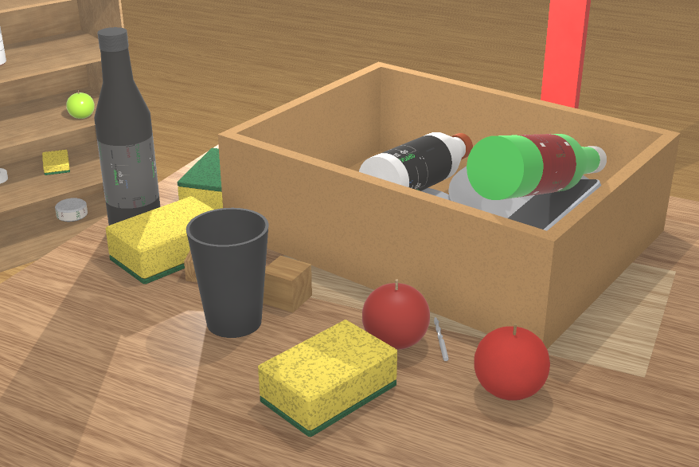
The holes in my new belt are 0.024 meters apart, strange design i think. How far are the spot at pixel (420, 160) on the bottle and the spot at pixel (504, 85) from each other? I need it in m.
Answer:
around 2.707 meters
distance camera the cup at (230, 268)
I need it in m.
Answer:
around 0.881 meters
